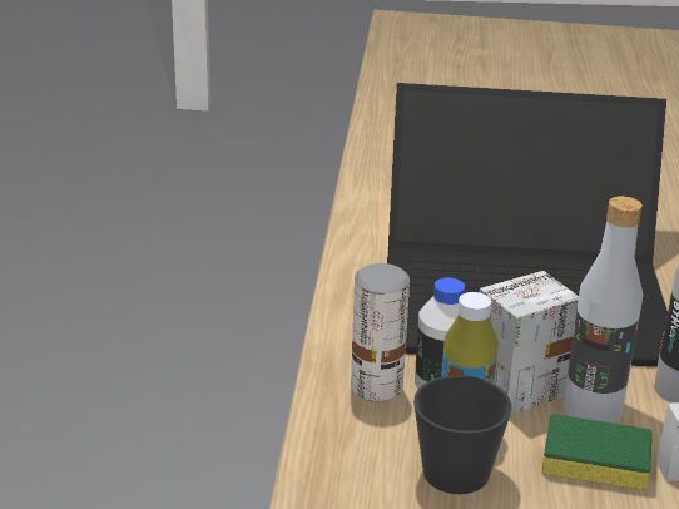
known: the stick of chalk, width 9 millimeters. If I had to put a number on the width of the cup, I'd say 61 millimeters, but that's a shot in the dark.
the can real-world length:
140 millimeters.
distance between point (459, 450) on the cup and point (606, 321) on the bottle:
196 millimeters.
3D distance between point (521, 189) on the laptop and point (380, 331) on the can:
371 millimeters.
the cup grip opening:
78 millimeters.
